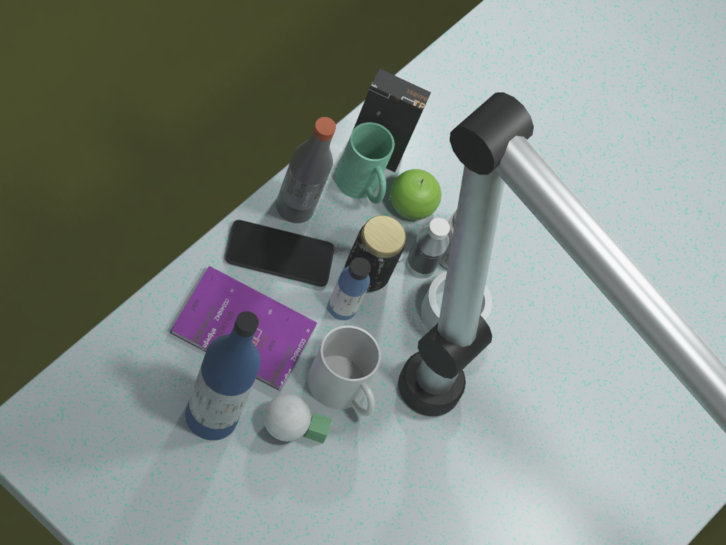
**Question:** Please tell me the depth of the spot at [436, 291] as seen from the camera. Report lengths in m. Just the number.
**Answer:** 3.41

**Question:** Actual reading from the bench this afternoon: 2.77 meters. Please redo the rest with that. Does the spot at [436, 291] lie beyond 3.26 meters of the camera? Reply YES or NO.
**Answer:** NO

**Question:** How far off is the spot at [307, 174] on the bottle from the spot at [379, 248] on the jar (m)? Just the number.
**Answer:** 0.12

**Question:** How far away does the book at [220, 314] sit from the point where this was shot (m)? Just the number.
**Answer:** 2.7

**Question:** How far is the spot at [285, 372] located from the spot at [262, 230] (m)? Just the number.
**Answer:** 0.19

